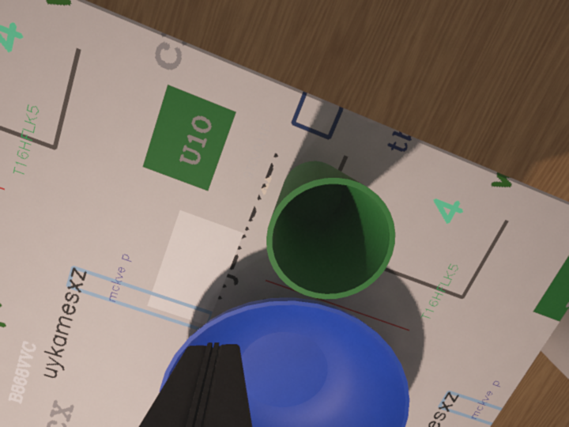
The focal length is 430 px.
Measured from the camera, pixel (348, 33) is 90.3 cm away.
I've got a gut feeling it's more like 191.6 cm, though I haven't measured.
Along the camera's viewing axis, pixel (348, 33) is 90.3 cm out.
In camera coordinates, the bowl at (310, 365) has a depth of 35.4 cm.
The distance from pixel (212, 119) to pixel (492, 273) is 24.6 cm.
